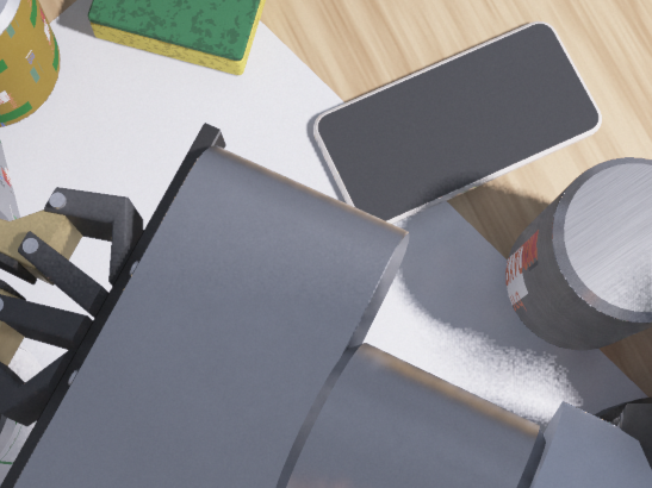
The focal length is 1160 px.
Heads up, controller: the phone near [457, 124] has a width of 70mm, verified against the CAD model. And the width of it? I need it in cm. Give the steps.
Actual size ~ 7.0 cm, as given
No estimate is needed, so the answer is 7.0 cm.
